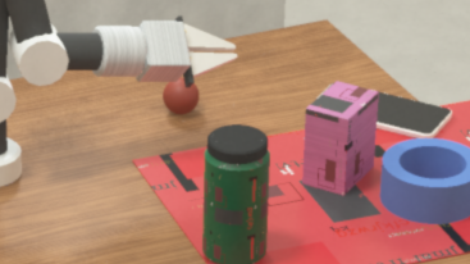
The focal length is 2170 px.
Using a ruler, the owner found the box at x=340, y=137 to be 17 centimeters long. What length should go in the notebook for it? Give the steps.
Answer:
Actual span = 17.0 cm (your figure)
So the length is 17.0 cm.
